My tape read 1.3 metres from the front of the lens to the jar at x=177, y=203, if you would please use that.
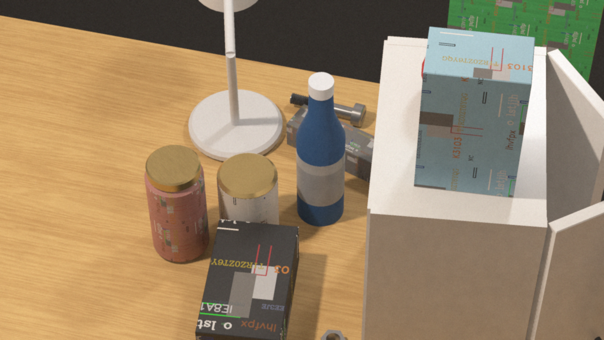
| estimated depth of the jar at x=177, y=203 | 1.3 metres |
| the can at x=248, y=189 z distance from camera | 1.3 metres |
